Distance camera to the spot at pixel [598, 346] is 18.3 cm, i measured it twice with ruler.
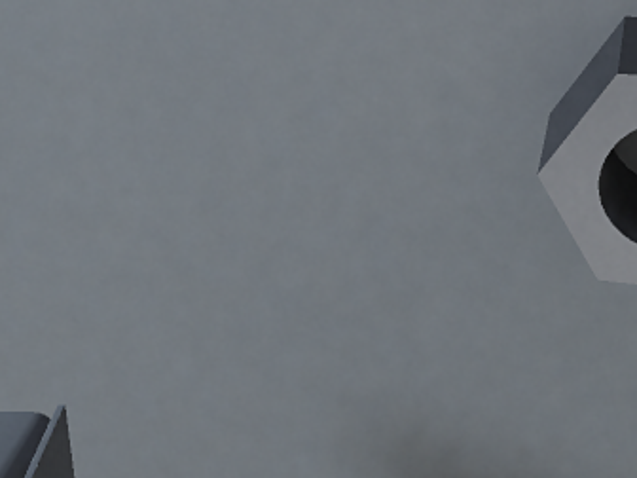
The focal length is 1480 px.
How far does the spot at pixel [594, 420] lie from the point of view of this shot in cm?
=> 19
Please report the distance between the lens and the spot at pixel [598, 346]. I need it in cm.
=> 18.3
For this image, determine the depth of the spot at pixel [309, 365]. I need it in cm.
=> 19.5
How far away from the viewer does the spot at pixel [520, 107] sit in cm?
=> 16.7
